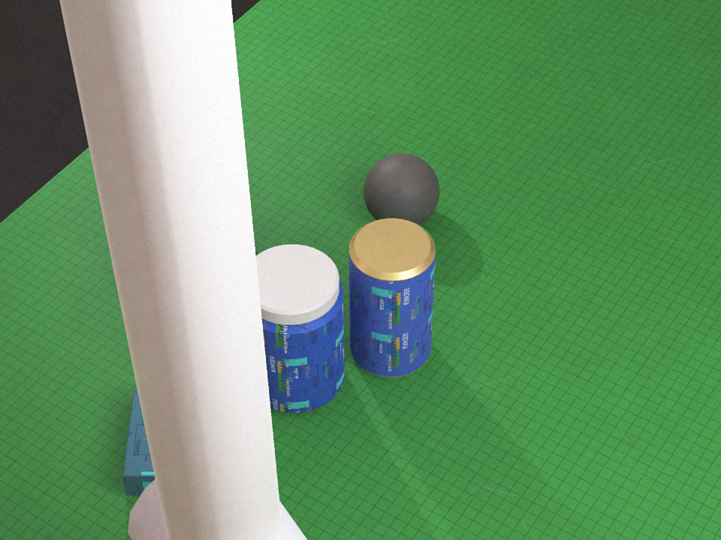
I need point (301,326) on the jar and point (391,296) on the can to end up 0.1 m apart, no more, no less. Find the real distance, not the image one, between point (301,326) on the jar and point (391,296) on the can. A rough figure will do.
0.07 m
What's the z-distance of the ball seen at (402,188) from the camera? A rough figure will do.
1.28 m
